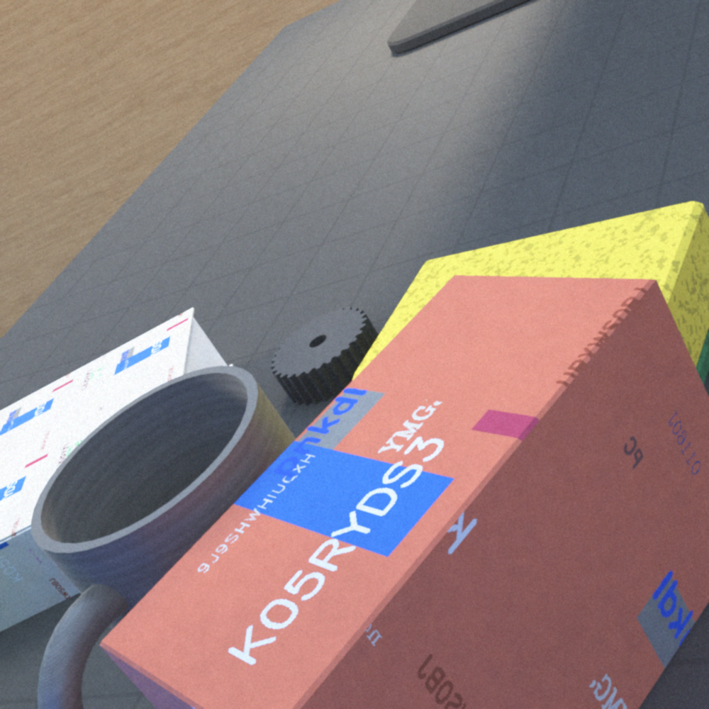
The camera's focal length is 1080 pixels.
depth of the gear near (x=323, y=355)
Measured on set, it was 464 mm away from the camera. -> Depth: 464 mm.
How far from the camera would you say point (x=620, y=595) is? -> 255 mm from the camera.
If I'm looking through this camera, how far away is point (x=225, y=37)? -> 3635 mm.
